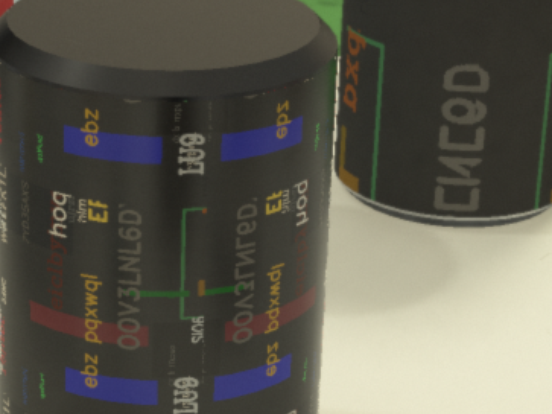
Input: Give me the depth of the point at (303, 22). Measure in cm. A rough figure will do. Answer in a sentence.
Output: Seen from the camera, the point at (303, 22) lies at a depth of 42 cm.
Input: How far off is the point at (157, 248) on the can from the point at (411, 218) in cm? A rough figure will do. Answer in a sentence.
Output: The direct distance between the point at (157, 248) on the can and the point at (411, 218) works out to 21 cm.
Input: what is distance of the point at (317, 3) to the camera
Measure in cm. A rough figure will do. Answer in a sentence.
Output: The z-distance from the camera to the point at (317, 3) is 298 cm.
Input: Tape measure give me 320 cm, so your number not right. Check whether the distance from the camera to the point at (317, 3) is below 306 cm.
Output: nope
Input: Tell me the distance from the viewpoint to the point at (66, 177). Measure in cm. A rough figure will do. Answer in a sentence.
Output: The camera is separated from the point at (66, 177) by 43 cm.
